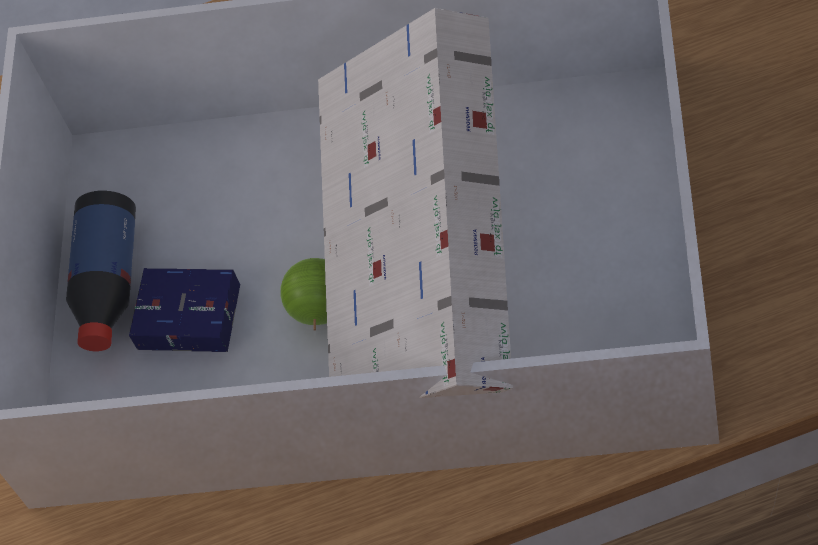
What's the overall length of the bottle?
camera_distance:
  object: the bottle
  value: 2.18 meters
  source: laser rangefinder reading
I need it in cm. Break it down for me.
Depth ≈ 218.0 cm (your figure)
Edges: (93, 350), (106, 191)
Span in the image = √((106 − 93)² + (350 − 191)²) = 160 px
Focal length ≈ 1980 px
Physical span = depth × span in the image ÷ focal length = 218.0 × 160 ÷ 1980 = 17.6 cm
